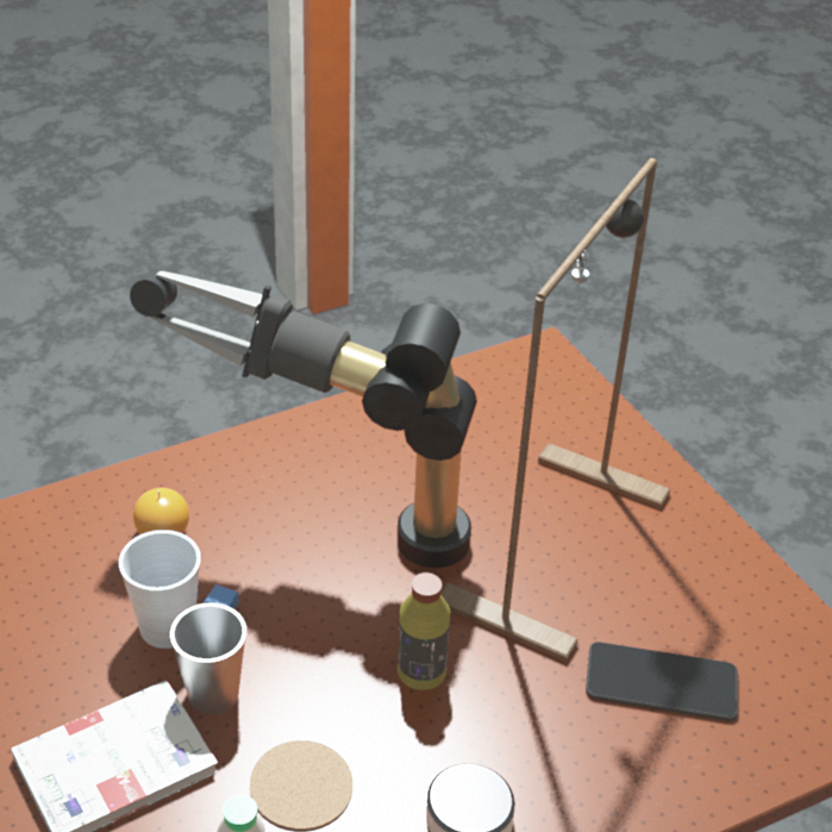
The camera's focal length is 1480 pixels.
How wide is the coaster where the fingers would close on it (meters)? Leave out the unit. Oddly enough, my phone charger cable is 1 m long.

0.1

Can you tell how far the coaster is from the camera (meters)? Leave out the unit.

1.47

